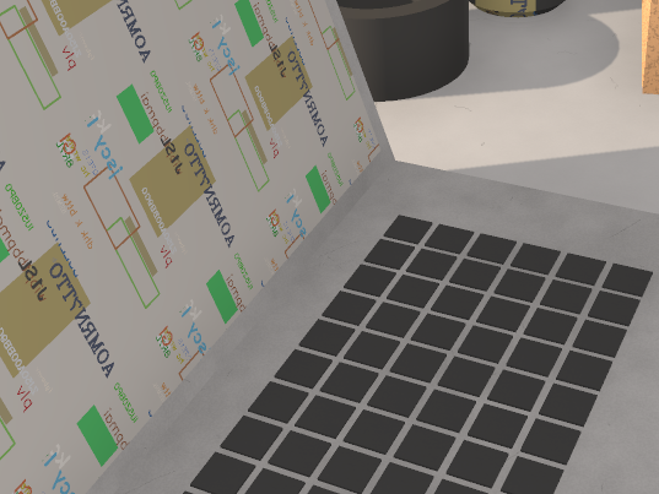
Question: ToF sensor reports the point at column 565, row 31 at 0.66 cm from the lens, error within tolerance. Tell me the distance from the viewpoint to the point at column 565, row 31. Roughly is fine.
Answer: It looks closer to 0.66 meters, so I'd double-check that 0.66 cm.

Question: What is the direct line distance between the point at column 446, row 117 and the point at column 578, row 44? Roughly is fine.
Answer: ~0.11 meters

